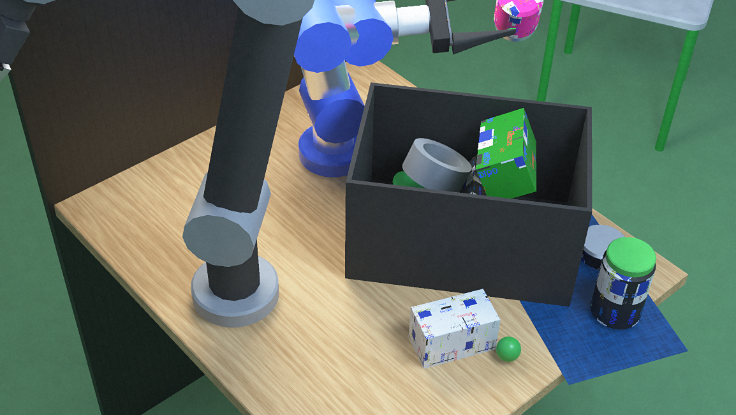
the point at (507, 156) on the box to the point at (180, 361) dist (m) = 1.1
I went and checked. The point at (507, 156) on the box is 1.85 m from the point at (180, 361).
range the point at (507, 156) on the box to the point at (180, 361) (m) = 1.85
